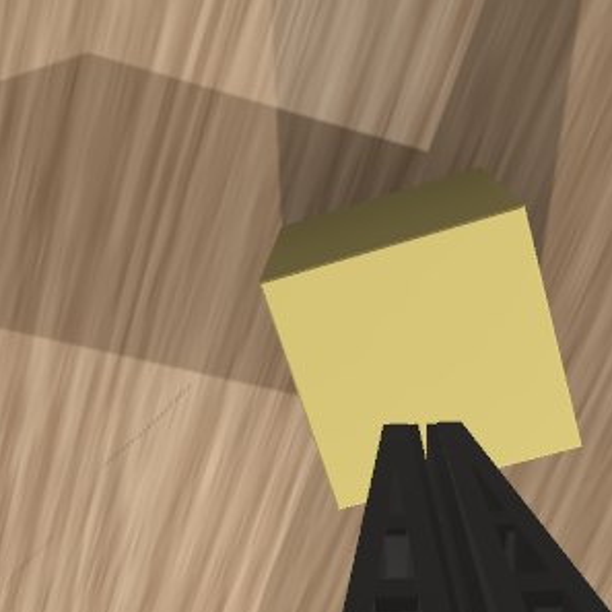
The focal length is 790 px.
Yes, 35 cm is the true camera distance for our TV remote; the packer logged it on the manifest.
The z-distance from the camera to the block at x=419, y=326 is 13 cm.
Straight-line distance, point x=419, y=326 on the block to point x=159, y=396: 8 cm.
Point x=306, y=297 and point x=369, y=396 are 2 cm apart.
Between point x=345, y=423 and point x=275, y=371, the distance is 5 cm.
